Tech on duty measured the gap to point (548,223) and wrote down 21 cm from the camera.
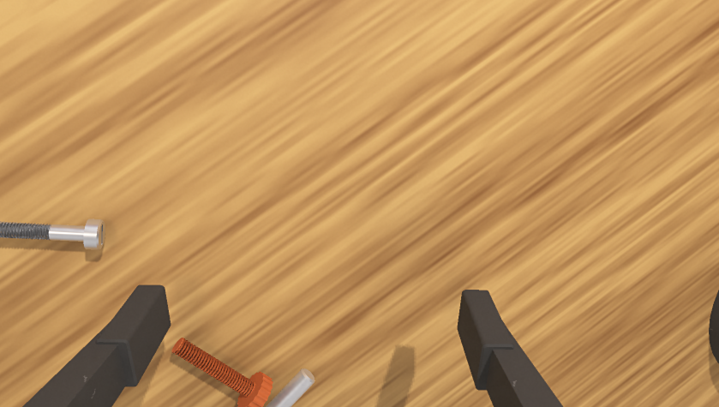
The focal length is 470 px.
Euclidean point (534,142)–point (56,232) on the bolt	18.1 cm
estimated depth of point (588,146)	20.5 cm
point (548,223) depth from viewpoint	21 cm
